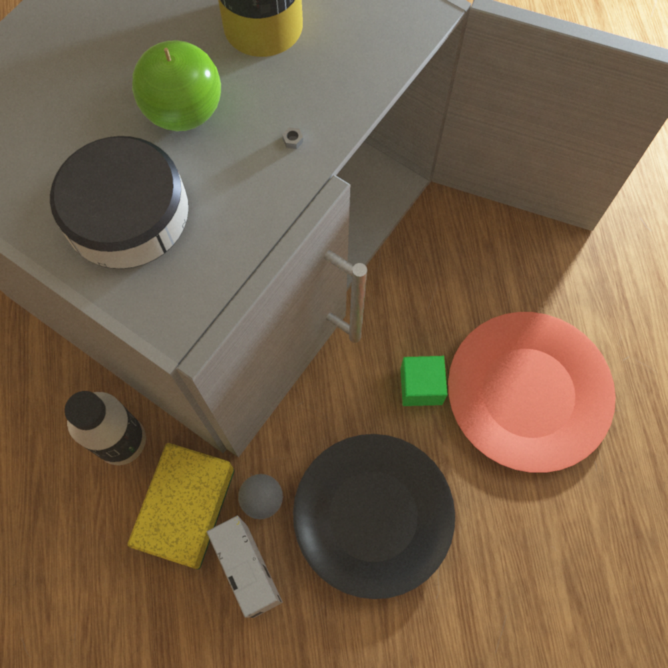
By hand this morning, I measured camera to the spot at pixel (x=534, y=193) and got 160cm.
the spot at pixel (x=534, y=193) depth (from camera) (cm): 160
